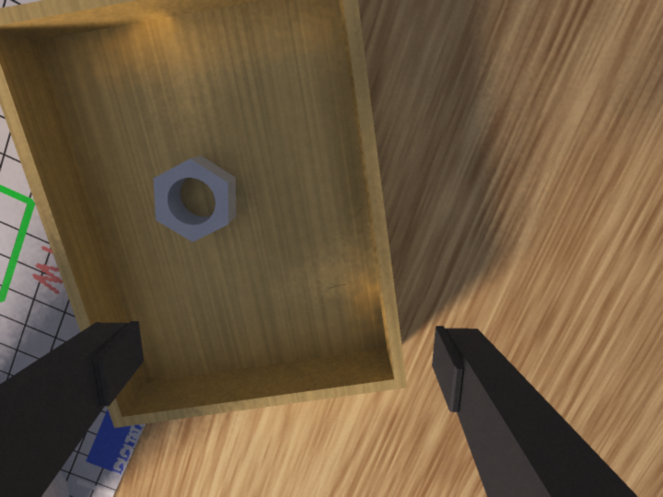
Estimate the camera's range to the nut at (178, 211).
12.1 cm.
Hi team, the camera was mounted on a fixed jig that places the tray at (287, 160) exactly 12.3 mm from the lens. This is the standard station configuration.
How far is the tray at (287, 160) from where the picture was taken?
Roughly 12.3 cm. The 12.3 mm figure must have the wrong number or unit.
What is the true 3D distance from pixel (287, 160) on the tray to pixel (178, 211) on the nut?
3.3 cm.
